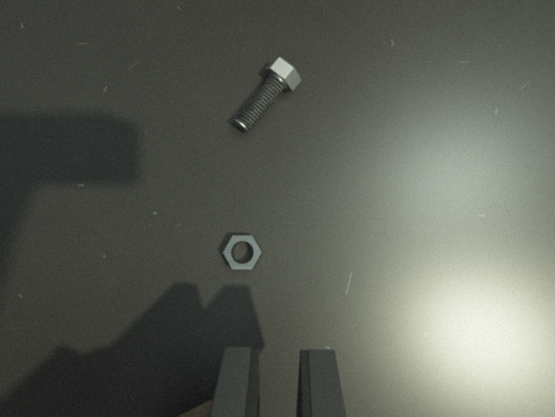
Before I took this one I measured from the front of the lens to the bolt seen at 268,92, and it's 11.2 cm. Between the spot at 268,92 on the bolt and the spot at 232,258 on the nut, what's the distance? 4.7 cm.
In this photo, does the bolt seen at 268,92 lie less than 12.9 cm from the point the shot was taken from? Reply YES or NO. YES.
